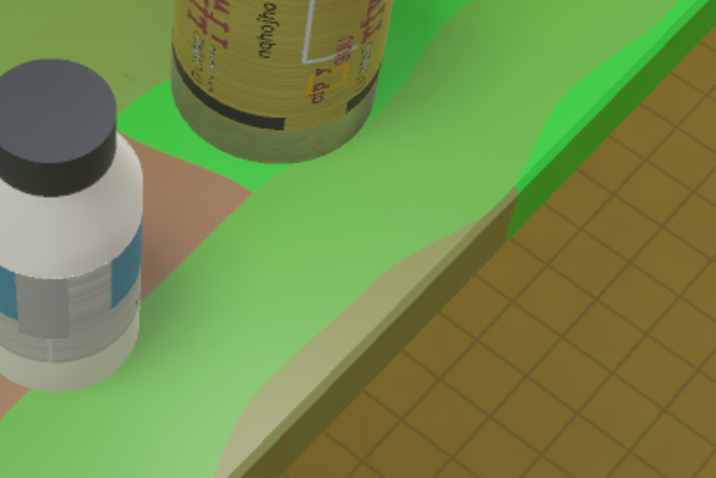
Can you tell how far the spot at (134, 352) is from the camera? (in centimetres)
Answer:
About 49.2 cm from the camera.
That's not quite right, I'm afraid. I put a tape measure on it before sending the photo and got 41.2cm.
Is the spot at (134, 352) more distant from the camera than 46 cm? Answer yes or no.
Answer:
no
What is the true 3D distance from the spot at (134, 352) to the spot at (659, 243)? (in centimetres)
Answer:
91.1 cm
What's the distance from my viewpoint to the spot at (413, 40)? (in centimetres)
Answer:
47.2 cm from the camera.
